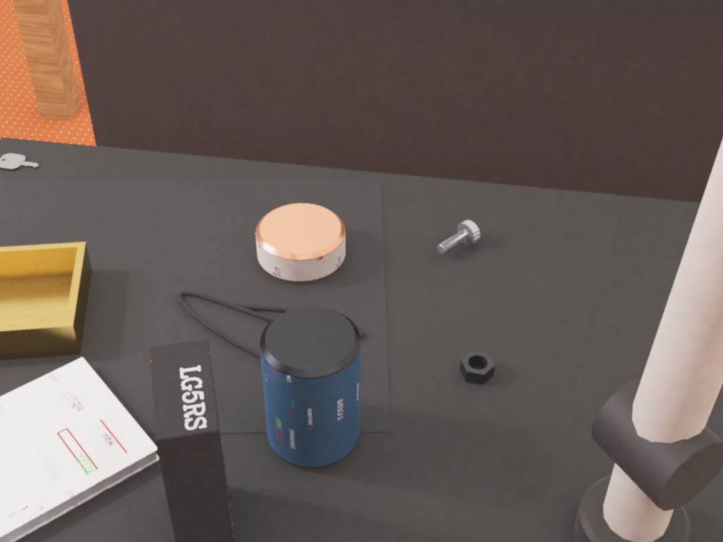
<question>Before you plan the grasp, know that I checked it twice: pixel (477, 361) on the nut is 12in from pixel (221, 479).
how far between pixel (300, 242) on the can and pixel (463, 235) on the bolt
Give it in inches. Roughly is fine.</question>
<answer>7</answer>
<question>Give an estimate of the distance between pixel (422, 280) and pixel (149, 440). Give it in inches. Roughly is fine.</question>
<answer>12</answer>
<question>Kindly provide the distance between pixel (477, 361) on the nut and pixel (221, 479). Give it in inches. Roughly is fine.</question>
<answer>12</answer>
